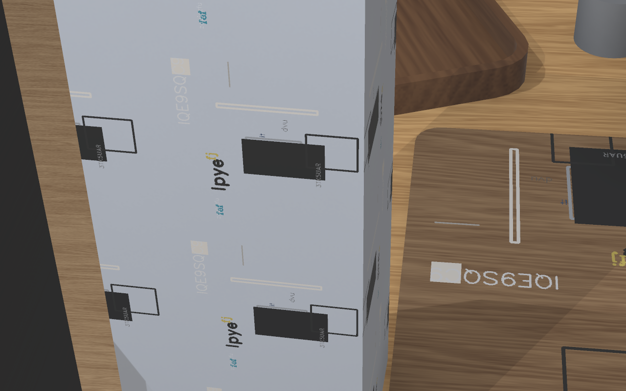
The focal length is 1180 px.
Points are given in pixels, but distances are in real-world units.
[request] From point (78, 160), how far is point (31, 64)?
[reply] 346mm
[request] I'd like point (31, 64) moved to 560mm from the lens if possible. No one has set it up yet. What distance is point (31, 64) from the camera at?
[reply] 2284mm
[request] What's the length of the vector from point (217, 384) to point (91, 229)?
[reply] 1556mm
